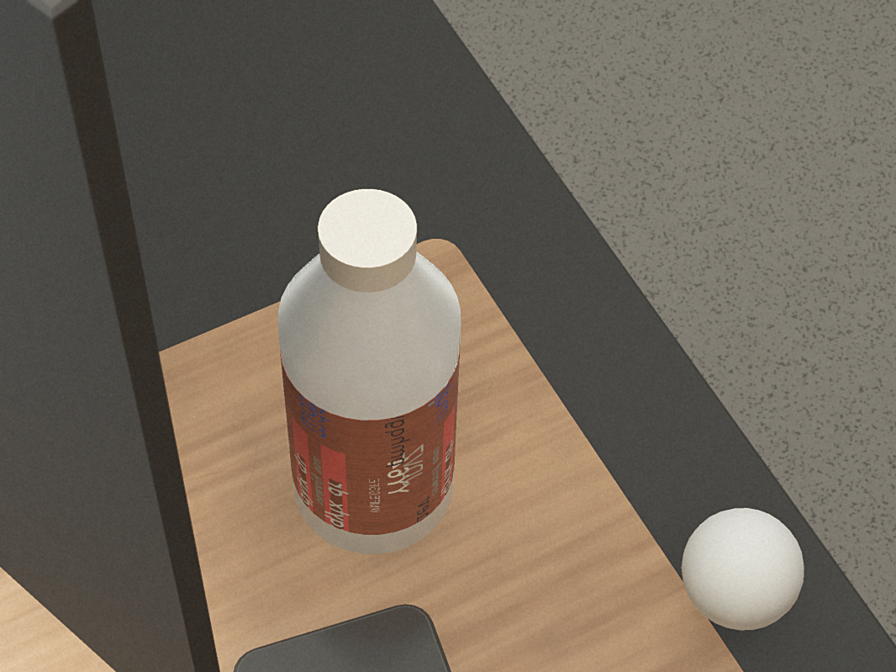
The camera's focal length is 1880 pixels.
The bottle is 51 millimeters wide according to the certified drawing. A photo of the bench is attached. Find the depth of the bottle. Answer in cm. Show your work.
Real size: about 5.1 cm (given)
Endpoints: (282, 371), (458, 371)
Size in the image = 458 - 282 = 176 px
Depth = focal length * real size / size in the image = 1880 * 5.1 / 176 = 54.5 cm
